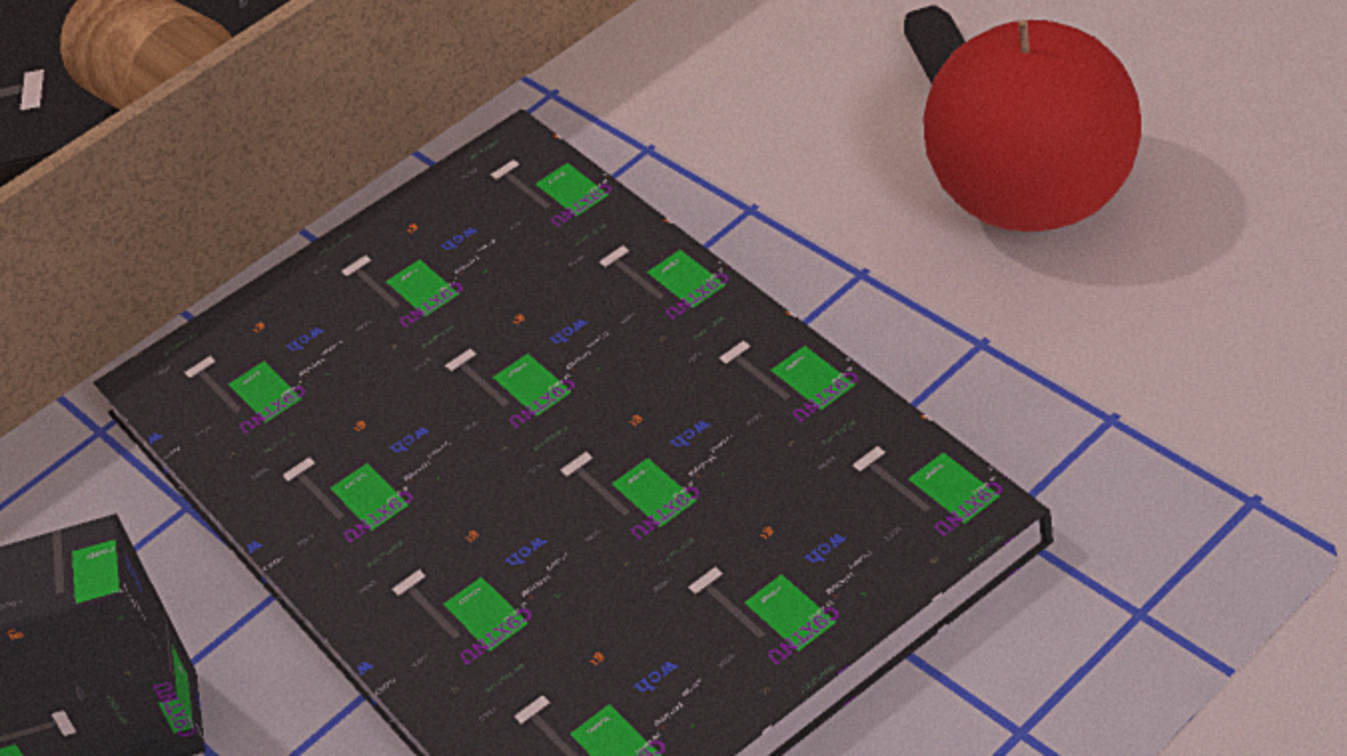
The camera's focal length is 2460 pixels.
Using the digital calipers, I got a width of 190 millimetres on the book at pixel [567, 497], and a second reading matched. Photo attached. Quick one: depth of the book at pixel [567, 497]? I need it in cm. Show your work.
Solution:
Physical size = 19.0 cm (your figure)
Edge pixels: (340, 671), (763, 291)
Apparent size = √((763 - 340)² + (671 - 291)²) = 569 px
Depth = focal length · physical size / apparent size = 2460 · 19.0 / 569 = 82.1 cm
